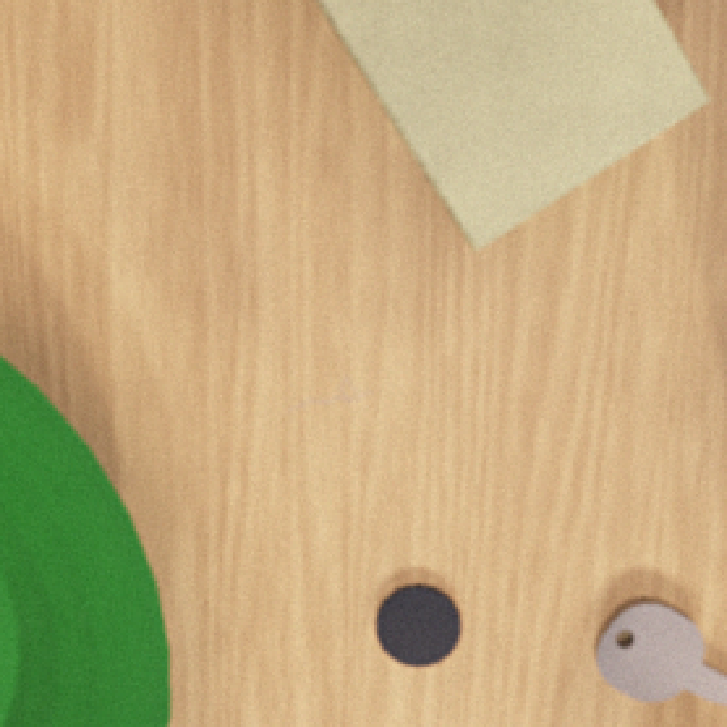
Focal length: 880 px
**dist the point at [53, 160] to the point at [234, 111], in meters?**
Approx. 0.037 meters

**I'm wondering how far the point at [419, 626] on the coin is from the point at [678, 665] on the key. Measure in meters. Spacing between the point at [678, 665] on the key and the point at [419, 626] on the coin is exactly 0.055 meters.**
0.055 meters

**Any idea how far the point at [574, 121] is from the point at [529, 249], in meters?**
Approx. 0.032 meters

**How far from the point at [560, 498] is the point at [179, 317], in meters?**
Approx. 0.086 meters

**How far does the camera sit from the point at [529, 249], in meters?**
Approx. 0.172 meters

